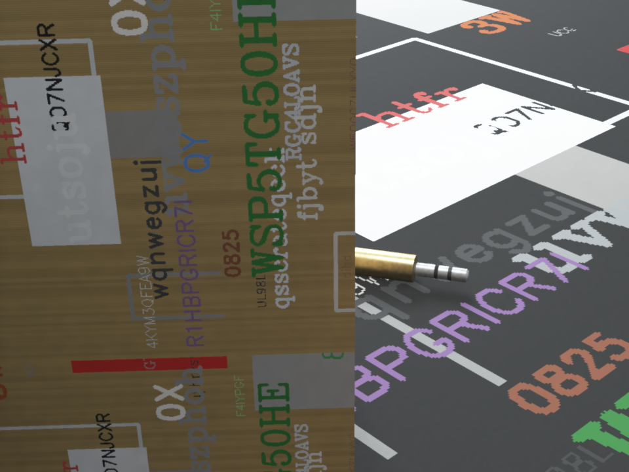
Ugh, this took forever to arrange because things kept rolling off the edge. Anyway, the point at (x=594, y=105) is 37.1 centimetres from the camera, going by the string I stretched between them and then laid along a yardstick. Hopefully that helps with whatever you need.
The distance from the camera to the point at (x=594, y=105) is 37.1 centimetres.
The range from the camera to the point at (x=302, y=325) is 13.3 centimetres.
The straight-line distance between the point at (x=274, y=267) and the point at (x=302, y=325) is 1 centimetre.
